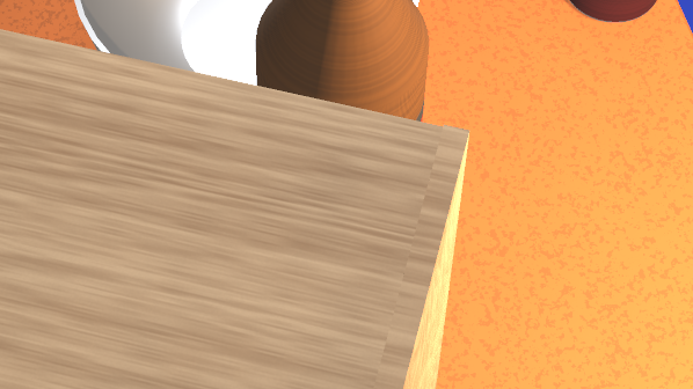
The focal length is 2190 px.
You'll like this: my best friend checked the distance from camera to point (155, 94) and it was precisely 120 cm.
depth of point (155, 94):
120 cm
